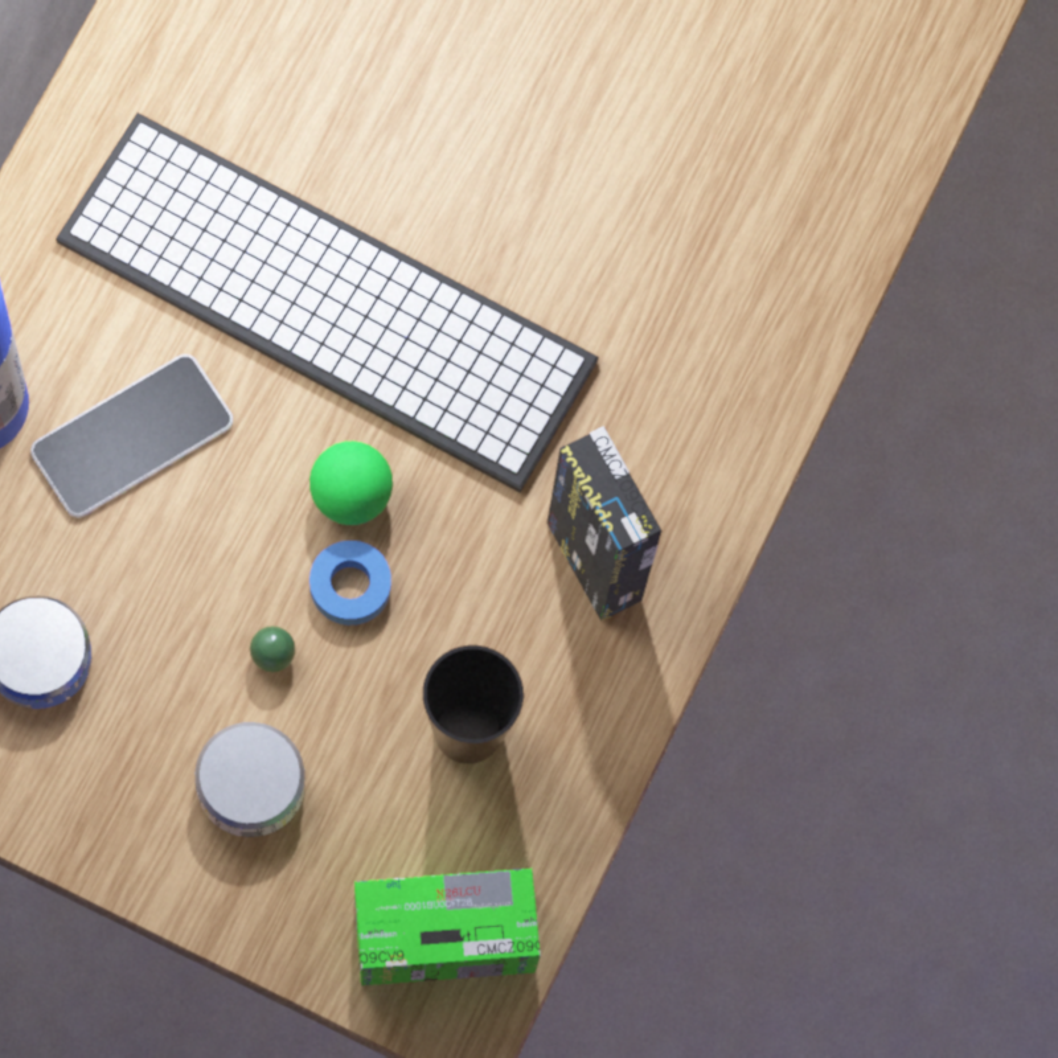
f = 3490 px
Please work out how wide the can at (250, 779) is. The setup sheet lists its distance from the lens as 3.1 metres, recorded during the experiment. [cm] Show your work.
Distance = 310.0 cm (your figure)
Edges: (195, 779), (304, 779)
Size in pixels = 304 - 195 = 109 px
Actual size = distance * size in pixels / focal length = 310.0 * 109 / 3490 = 9.7 cm
